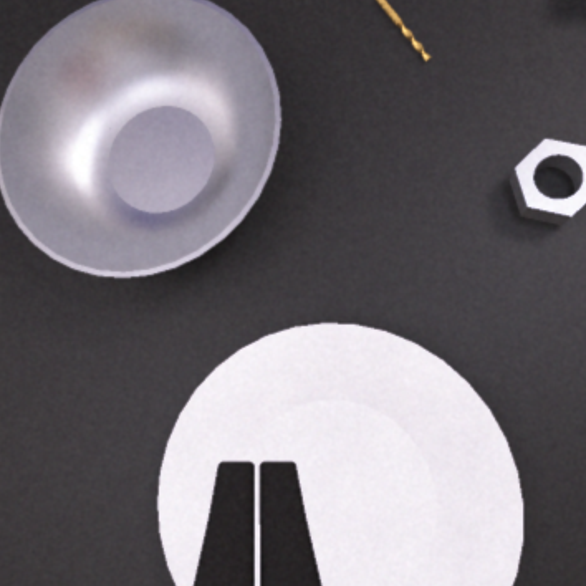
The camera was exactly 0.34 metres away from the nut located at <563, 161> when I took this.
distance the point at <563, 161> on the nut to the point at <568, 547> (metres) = 0.18
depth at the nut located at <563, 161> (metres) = 0.34
